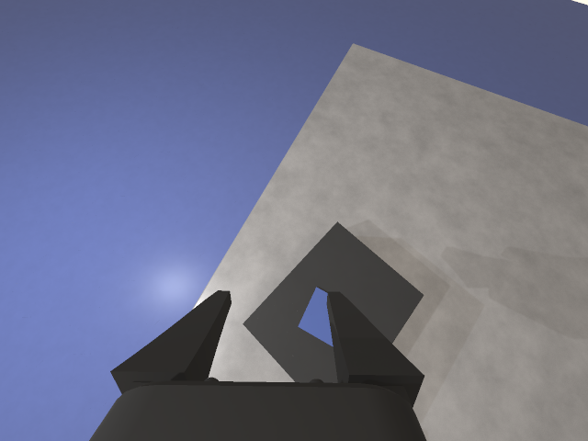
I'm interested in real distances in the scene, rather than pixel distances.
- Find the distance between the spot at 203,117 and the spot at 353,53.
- 1.403 m.
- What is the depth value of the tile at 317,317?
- 0.286 m.
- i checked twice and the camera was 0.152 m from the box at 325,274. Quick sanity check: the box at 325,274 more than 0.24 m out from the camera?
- No.
